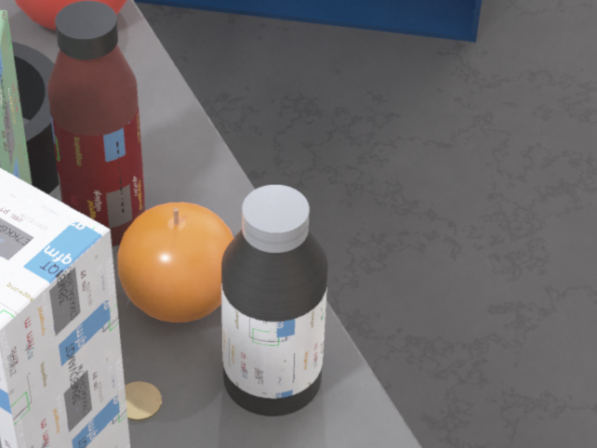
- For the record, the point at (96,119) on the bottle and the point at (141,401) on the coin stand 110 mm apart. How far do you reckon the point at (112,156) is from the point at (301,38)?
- 1127 mm.
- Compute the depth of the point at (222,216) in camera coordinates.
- 652 mm.
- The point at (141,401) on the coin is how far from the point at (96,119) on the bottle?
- 110 mm.
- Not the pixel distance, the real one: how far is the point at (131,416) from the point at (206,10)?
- 1208 mm.
